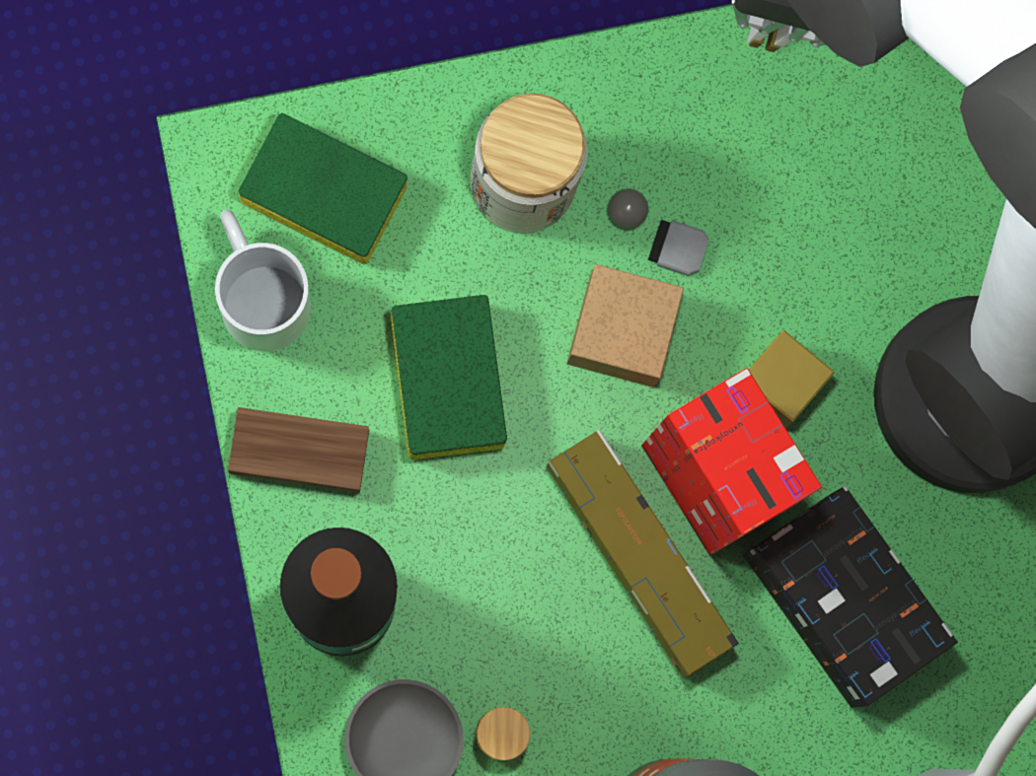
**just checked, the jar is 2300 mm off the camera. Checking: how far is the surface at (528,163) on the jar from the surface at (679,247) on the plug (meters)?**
It comes to 0.22 m.

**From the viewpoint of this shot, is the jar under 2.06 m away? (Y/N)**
N

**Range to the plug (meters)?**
The camera is 2.44 m from the plug.

